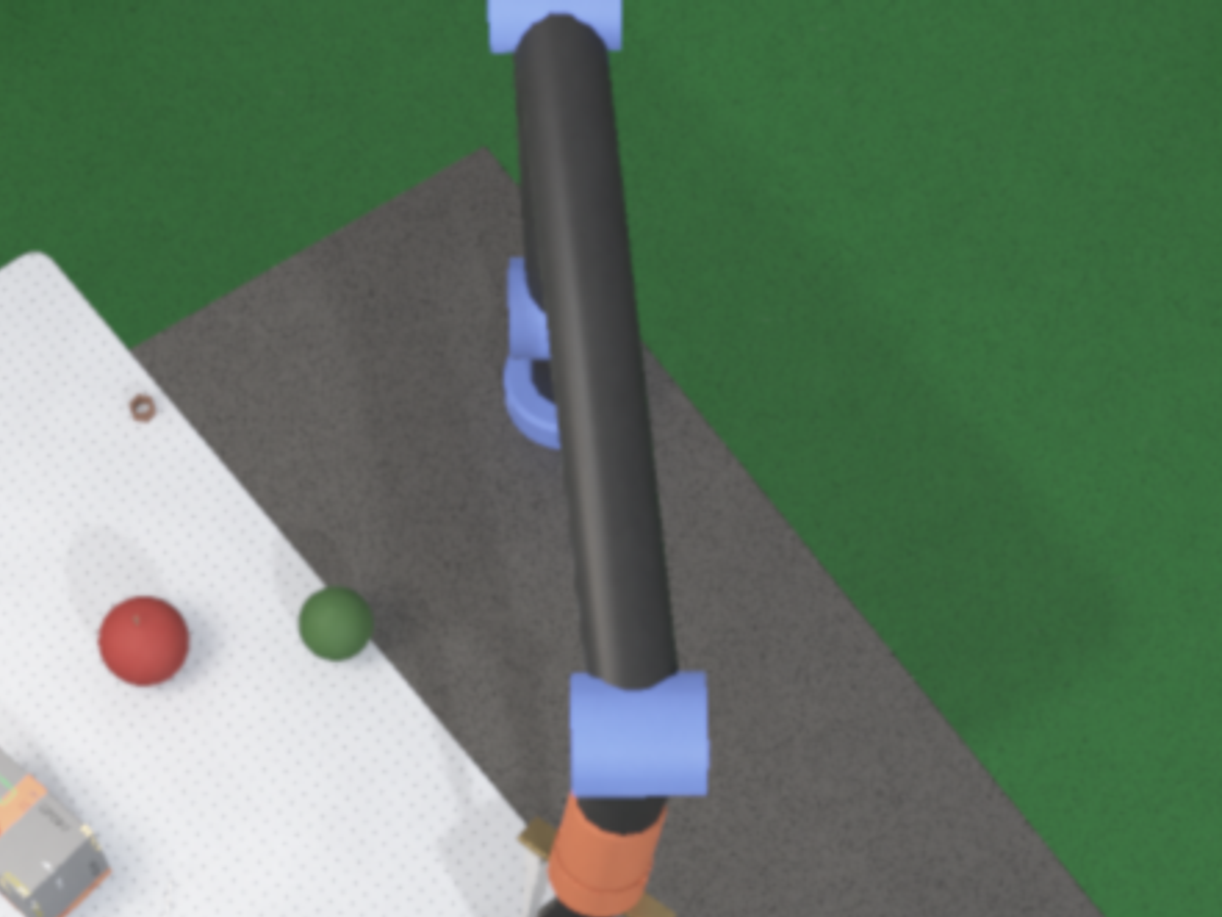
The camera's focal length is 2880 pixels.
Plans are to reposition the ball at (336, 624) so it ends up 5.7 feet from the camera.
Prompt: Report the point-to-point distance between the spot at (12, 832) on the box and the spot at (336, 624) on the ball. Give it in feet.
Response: 0.9 feet.

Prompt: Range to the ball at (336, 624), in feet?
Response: 6.9 feet.

